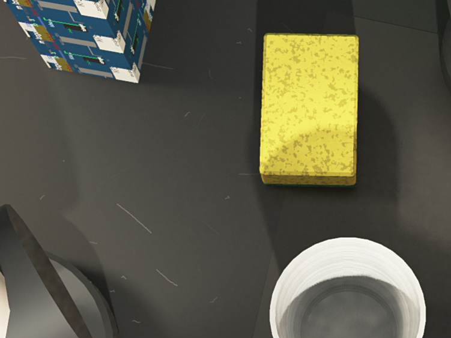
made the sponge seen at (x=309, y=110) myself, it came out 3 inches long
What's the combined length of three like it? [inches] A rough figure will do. 9
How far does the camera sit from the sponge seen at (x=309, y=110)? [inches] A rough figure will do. 29
